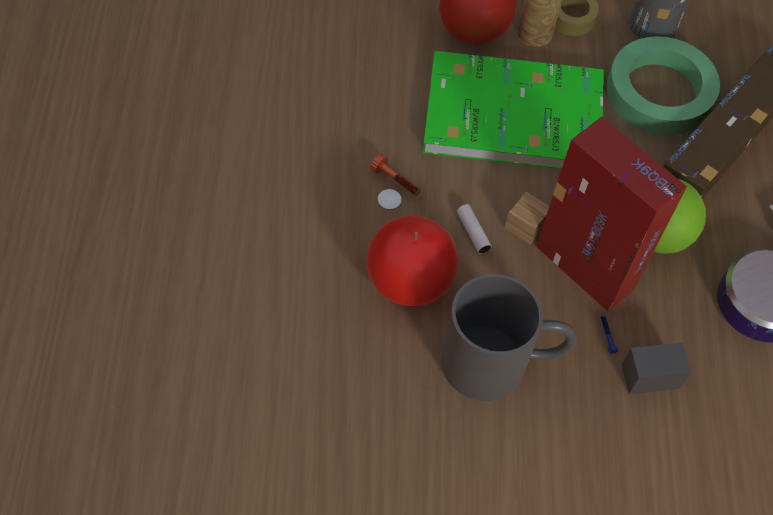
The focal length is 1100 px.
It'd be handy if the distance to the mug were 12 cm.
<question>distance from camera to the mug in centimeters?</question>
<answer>In camera coordinates, the mug has a depth of 101 cm.</answer>
